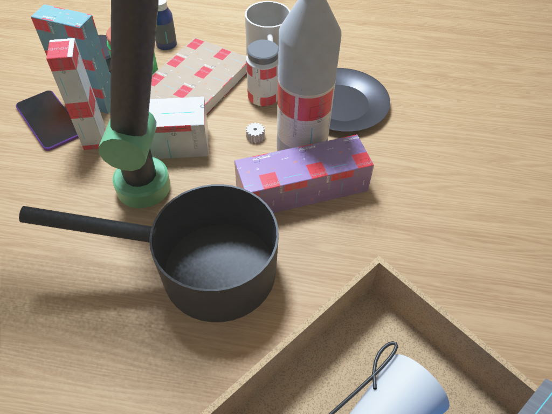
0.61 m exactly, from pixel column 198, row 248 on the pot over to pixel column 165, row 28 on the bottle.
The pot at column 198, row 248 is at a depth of 0.937 m.
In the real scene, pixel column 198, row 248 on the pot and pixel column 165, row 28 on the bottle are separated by 0.61 m, point to point.
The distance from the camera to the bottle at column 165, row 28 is 1.249 m.
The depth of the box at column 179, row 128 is 1.009 m.
